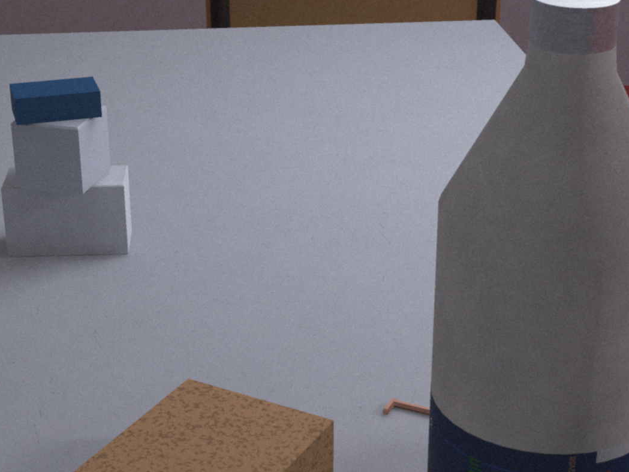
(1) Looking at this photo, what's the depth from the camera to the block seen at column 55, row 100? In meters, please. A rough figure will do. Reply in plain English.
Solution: Depth: 0.95 meters.
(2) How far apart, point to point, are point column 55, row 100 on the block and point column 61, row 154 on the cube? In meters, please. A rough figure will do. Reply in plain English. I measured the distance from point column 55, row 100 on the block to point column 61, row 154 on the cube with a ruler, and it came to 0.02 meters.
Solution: Straight line: 0.02 meters.
